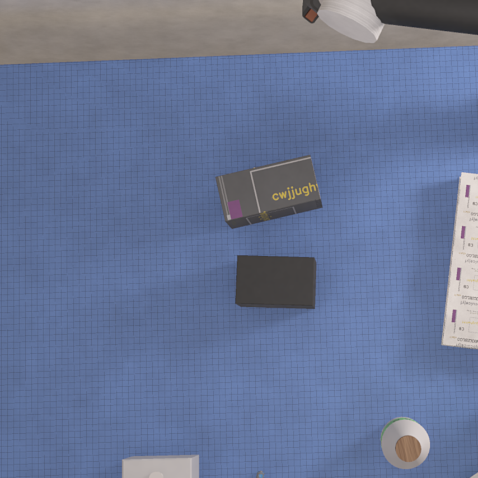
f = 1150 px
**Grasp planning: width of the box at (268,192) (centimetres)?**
approximately 8cm

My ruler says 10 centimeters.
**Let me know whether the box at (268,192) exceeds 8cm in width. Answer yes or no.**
yes

